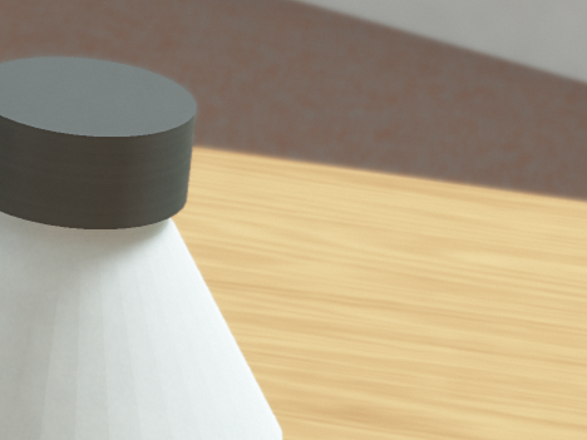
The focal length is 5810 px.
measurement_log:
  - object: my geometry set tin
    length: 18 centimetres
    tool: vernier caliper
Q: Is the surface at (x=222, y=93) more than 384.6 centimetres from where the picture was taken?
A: no
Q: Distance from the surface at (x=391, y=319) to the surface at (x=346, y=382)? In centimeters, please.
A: around 3.5 centimetres
